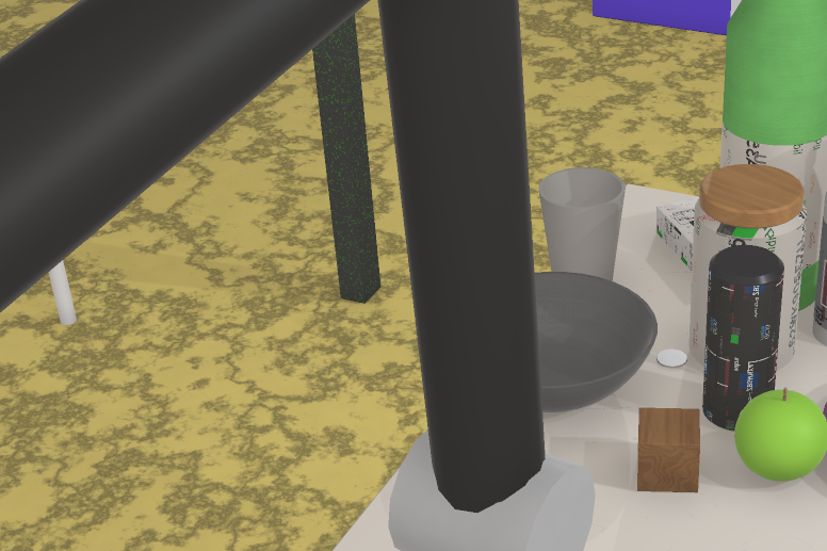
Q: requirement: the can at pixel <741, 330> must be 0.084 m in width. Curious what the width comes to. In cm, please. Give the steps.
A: Distance from the camera ≈ 113.9 cm
Opposite edges: (706, 336), (778, 339)
Apparent span = sqrt((778 - 706)^2 + (339 - 336)^2) = 72 px
Focal length ≈ 1590 px
True span = distance from the camera * apparent span / focal length = 113.9 * 72 / 1590 = 5.2 cm
